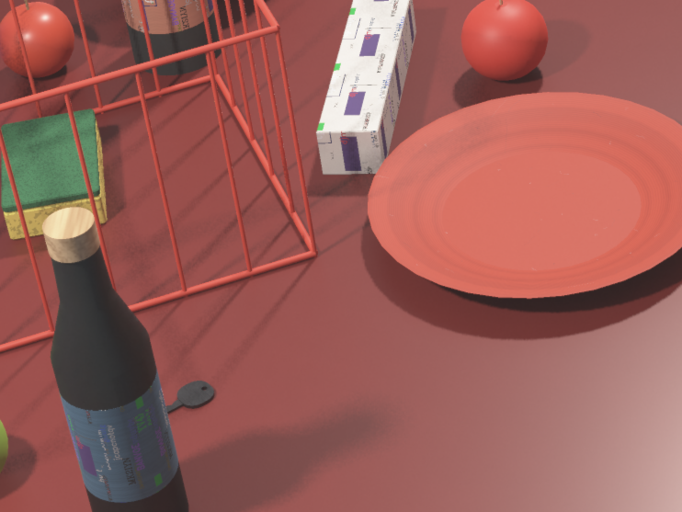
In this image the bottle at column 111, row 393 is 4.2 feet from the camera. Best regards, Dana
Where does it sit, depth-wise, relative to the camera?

4.2 feet.

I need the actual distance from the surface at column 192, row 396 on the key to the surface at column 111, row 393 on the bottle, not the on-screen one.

Roughly 0.6 feet.

